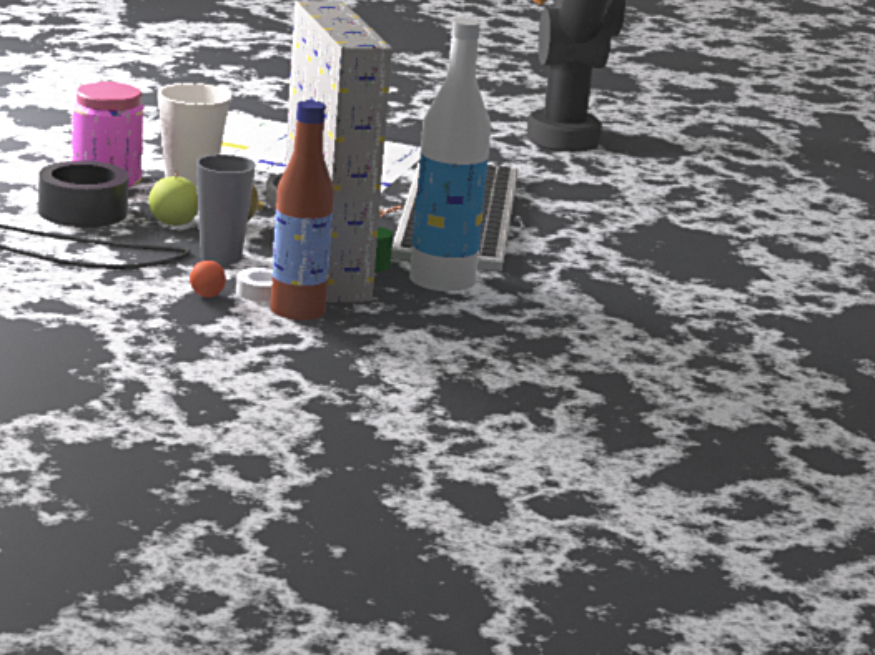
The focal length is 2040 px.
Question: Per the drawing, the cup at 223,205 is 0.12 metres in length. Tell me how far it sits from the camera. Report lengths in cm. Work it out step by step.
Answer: True size = 12.0 cm (your figure)
Edge pixels: (226, 155), (226, 263)
Size in the image = 263 - 155 = 108 px
Distance from the camera = focal length * true size / size in the image = 2040 * 12.0 / 108 = 226.7 cm
